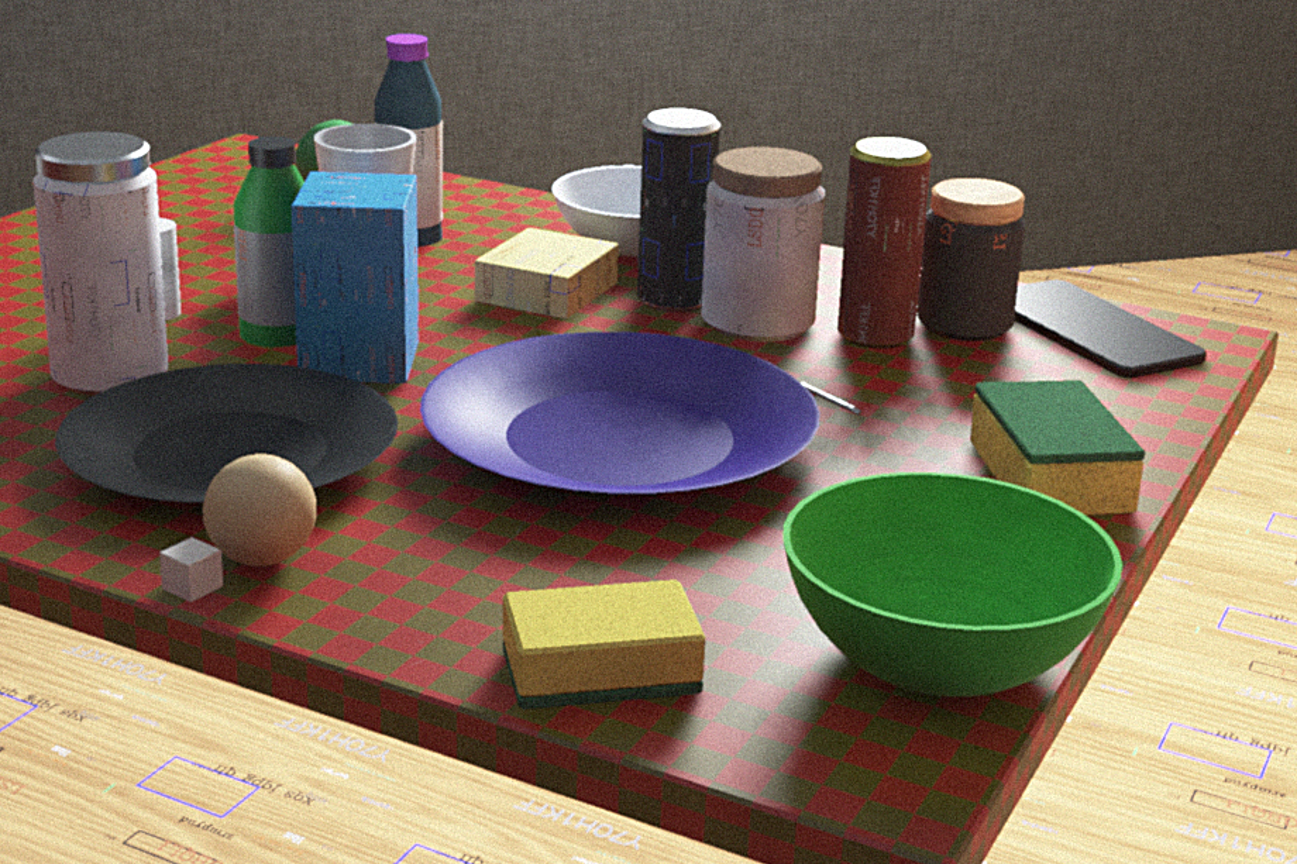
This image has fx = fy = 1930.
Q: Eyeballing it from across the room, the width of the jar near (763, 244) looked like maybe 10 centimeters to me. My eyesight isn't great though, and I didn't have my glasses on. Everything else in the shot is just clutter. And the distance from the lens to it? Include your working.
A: Actual span ≈ 7.7 cm
Endpoints: (704, 241), (820, 246)
Span in the image = sqrt((820 - 704)^2 + (246 - 241)^2) = 116 px
Depth = focal length * actual span / span in the image = 1930 * 7.7 / 116 = 128.1 cm
